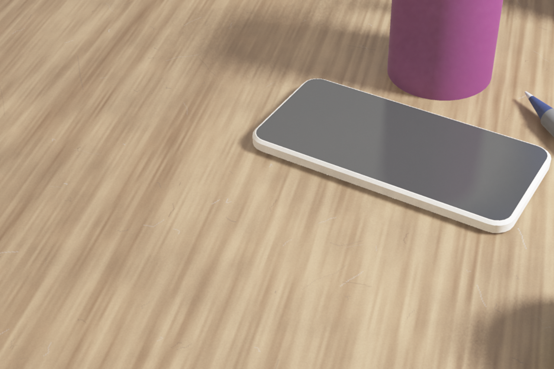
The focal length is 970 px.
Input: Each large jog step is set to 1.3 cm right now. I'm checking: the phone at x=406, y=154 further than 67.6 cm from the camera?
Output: Nope
